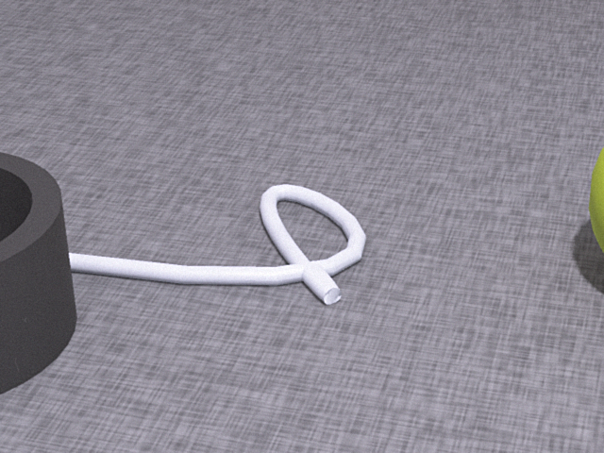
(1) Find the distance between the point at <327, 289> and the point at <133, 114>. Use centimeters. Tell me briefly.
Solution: Straight line: 19cm.
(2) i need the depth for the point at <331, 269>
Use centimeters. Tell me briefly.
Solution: 48cm from the camera.
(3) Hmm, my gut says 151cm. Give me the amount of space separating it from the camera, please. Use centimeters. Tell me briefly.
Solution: Depth: 48cm.
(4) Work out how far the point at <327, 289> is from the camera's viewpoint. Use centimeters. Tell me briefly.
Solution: About 47cm.
